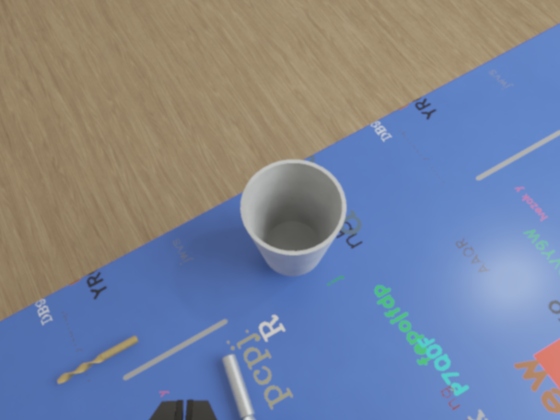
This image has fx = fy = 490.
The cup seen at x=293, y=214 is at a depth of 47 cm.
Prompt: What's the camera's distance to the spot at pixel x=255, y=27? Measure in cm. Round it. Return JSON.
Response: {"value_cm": 153}

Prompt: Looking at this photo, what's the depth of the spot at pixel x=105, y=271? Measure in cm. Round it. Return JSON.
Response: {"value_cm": 47}

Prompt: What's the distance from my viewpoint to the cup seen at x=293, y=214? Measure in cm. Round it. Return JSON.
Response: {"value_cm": 47}

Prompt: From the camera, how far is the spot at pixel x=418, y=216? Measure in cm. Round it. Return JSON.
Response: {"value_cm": 49}

